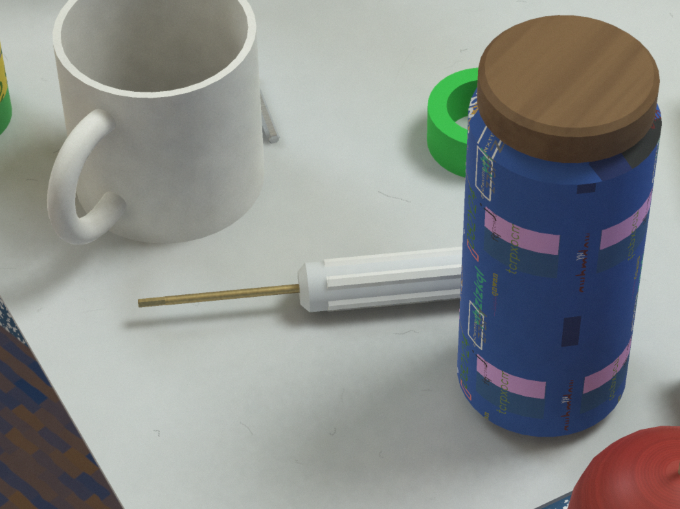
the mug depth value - 743 mm
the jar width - 60 mm
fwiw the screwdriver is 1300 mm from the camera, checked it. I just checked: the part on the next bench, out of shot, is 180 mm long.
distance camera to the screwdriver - 1300 mm
